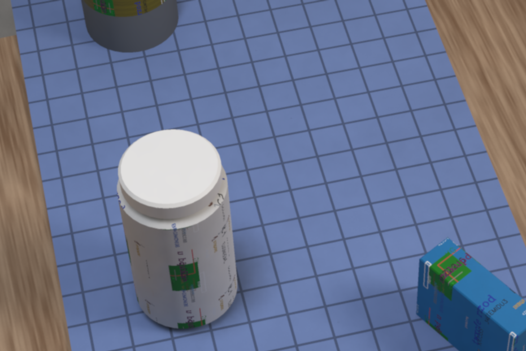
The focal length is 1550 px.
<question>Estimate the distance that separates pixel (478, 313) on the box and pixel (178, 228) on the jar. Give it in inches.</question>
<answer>8.1 inches</answer>
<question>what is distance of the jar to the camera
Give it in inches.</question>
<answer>39 inches</answer>
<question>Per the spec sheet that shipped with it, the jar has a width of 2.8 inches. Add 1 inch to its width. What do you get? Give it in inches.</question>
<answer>3.8 inches</answer>
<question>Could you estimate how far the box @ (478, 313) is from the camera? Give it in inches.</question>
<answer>40.6 inches</answer>
